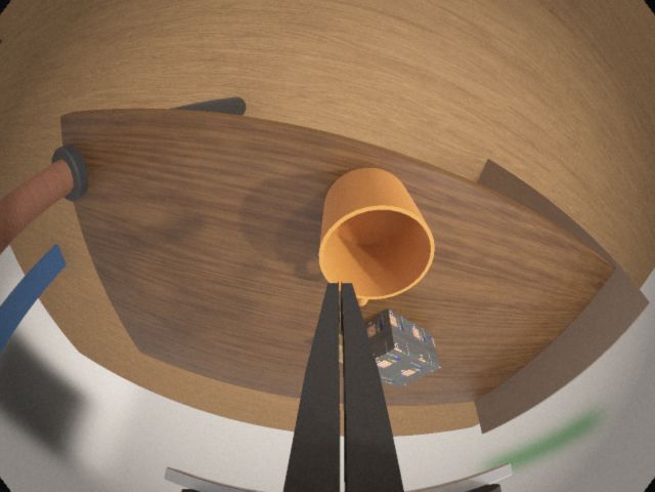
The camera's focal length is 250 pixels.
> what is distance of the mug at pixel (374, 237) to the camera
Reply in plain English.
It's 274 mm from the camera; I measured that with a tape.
Depth: 274 mm.
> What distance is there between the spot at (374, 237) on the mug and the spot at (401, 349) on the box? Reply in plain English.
Straight line: 155 mm.
